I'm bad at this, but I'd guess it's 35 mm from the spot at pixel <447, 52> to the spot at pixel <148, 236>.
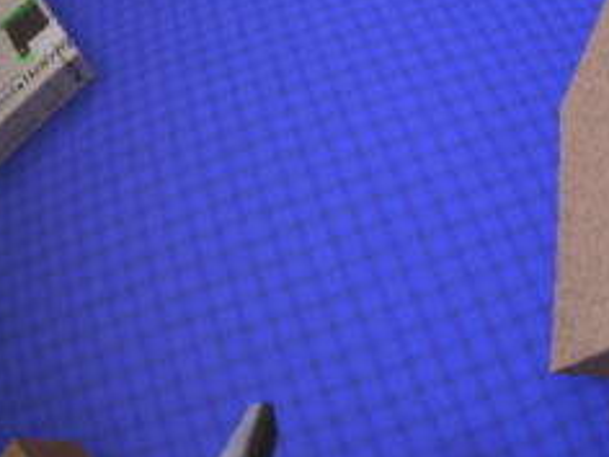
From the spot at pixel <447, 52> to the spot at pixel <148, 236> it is 158 mm.
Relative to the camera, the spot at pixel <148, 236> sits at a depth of 230 mm.
